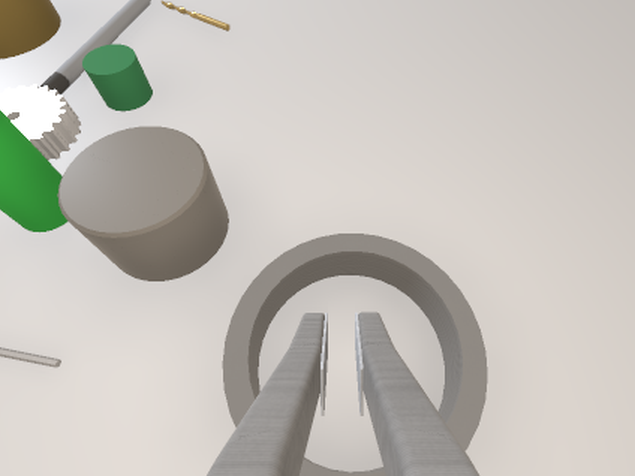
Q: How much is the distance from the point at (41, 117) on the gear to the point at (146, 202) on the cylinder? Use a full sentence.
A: Taking depth into account, the point at (41, 117) on the gear and the point at (146, 202) on the cylinder are 0.114 metres apart.
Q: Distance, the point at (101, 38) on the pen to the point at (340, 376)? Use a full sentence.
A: The vector from the point at (101, 38) on the pen to the point at (340, 376) has a length of 0.261 metres.
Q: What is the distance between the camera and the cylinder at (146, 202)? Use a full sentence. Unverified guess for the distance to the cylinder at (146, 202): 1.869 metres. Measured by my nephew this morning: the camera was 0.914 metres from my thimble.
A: The z-distance from the camera to the cylinder at (146, 202) is 0.146 metres.
